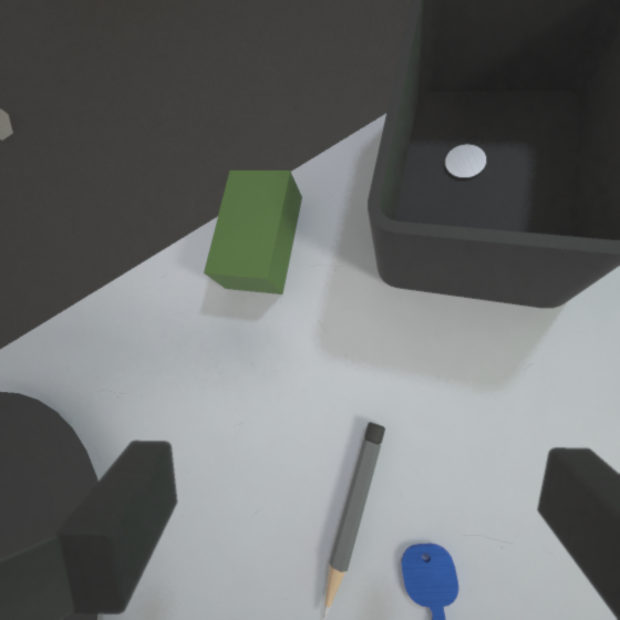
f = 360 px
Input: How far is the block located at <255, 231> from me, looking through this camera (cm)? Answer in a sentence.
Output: The z-distance from the camera to the block located at <255, 231> is 21.4 cm.
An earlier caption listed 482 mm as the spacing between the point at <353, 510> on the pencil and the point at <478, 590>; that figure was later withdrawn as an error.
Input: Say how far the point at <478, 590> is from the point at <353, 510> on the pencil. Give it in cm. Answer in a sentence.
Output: The segment joining the point at <353, 510> on the pencil and the point at <478, 590> has a length of 6.4 cm.
